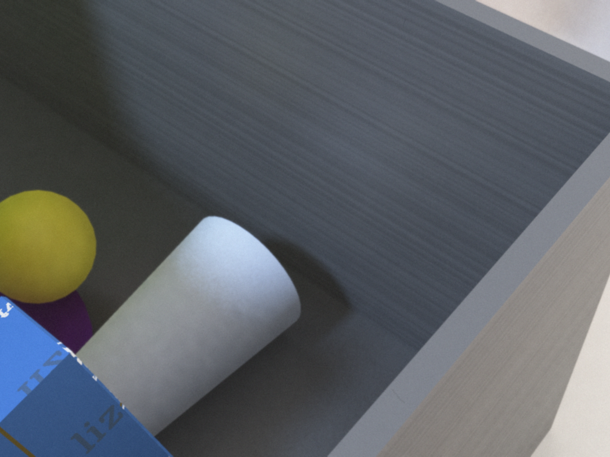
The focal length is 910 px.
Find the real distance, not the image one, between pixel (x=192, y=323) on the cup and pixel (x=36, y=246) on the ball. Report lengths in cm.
8.6 cm

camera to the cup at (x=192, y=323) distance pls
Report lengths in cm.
41.1 cm

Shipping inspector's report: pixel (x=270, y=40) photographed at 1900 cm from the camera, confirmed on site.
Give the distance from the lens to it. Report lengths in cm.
I think there's been a mix-up: it looks like 38 cm, not 1900 cm.

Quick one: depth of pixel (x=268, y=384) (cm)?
45.9 cm

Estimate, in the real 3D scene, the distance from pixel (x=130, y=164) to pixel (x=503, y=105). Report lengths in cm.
30.3 cm

